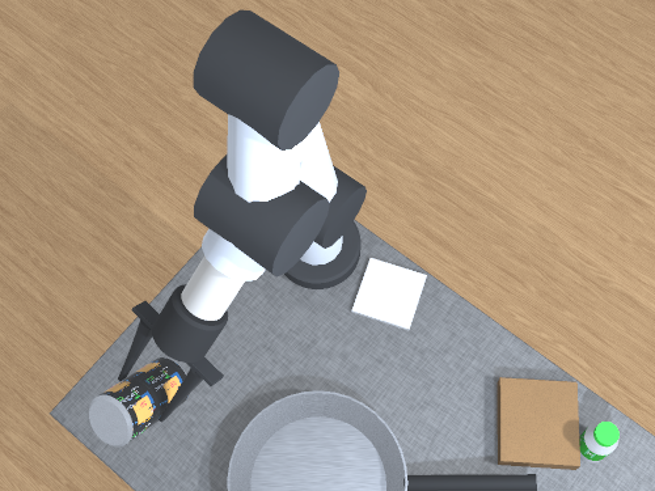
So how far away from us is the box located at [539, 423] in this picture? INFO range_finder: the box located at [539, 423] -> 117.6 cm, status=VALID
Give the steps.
Depth ≈ 117.6 cm (from the question)
So the depth is 117.6 cm.
